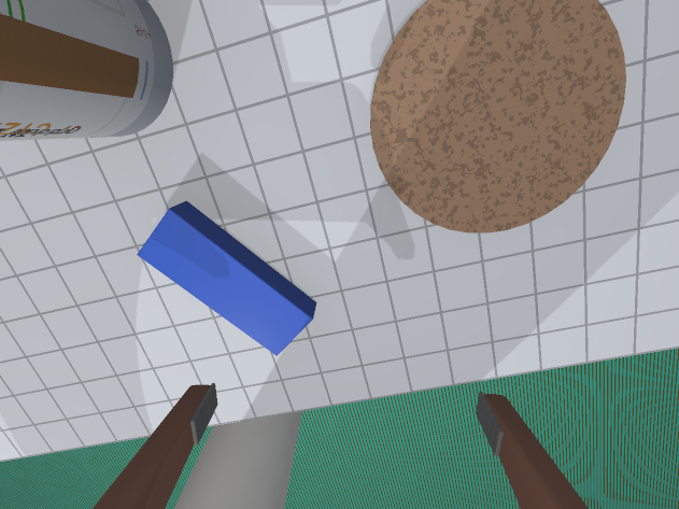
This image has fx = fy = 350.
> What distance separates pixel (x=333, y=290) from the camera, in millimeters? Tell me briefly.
The depth at pixel (x=333, y=290) is 179 mm.
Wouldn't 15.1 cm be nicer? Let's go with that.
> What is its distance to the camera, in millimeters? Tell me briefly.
Measured from the camera, pixel (x=333, y=290) is 179 mm away.
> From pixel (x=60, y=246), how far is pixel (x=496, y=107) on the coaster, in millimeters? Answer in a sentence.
The distance from pixel (x=496, y=107) on the coaster to pixel (x=60, y=246) is 217 mm.
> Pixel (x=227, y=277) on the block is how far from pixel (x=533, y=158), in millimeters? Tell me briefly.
Pixel (x=227, y=277) on the block and pixel (x=533, y=158) are 144 mm apart.
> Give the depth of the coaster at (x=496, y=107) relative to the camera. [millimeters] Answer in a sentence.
The camera is separated from the coaster at (x=496, y=107) by 143 mm.
